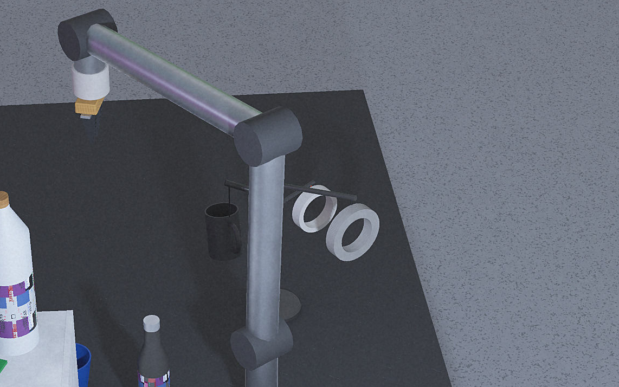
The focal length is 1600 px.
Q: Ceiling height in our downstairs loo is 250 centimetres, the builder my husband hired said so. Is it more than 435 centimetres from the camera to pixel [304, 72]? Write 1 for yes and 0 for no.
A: 1
